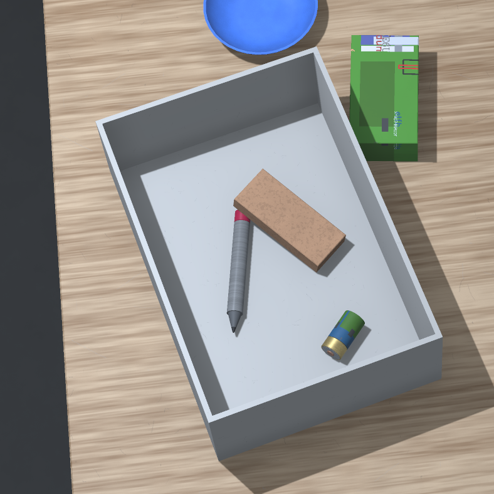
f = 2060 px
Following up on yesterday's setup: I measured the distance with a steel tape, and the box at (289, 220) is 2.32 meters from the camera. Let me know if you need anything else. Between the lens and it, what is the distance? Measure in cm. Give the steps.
Distance = 232.0 cm (given)
There's nothing to calculate: the depth is 232.0 cm.
